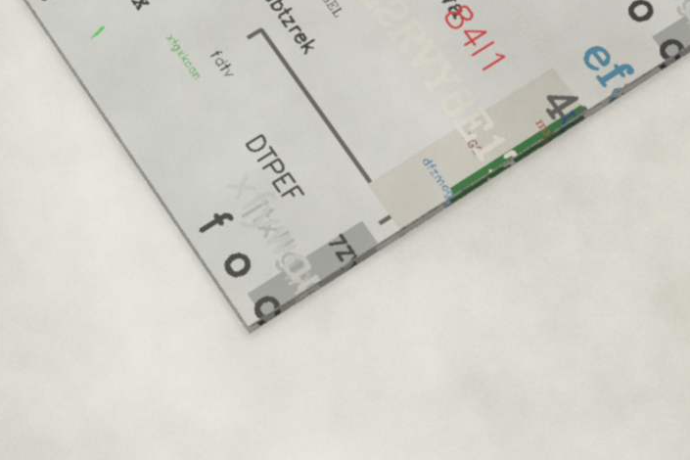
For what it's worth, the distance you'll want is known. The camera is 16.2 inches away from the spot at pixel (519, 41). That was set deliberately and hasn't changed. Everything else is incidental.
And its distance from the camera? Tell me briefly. No need to estimate: it's 16.2 inches.
